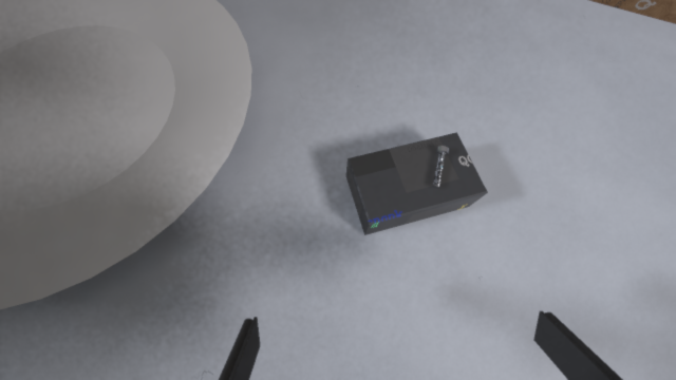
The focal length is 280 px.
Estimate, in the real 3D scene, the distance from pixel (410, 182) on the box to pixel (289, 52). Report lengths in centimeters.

About 13.5 centimetres apart.

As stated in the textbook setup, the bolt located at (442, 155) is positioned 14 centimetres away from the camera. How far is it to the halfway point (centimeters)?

It works out to 7 centimetres.

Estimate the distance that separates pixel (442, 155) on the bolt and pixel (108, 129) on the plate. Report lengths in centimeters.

It comes to 19.2 centimetres.

